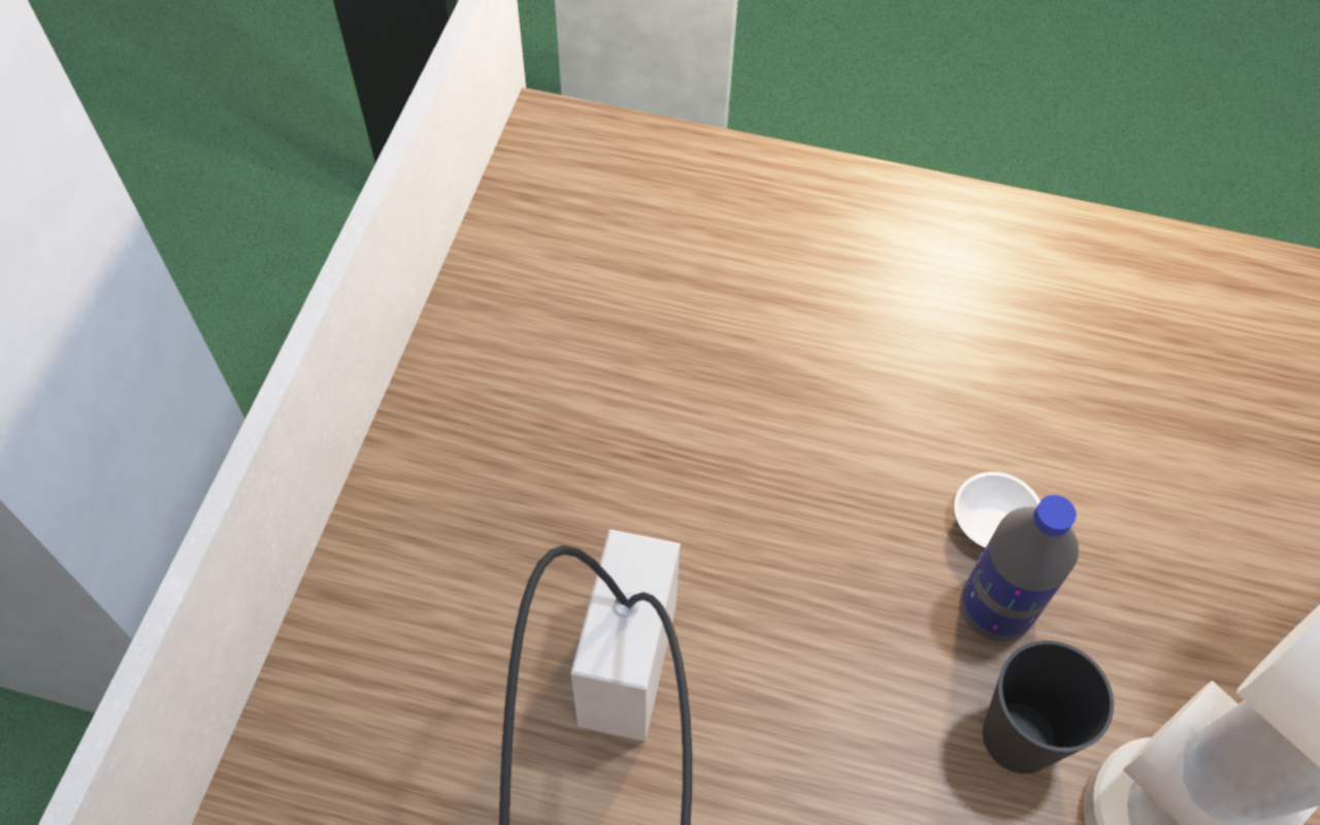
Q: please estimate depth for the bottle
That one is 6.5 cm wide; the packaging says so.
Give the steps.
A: Physical size = 6.5 cm (given)
Edges: (987, 545), (1058, 588)
Size in the image = sqrt((1058 - 987)^2 + (588 - 545)^2) = 83 px
Focal length: about 1250 px
Distance from the camera = focal length * physical size / size in the image = 1250 * 6.5 / 83 = 97.9 cm
